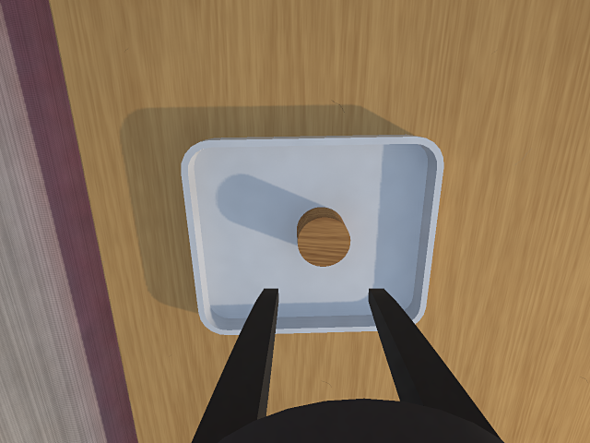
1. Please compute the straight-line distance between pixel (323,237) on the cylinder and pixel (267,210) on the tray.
1.9 in
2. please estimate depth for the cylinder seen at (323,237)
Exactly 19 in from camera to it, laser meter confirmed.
19 in
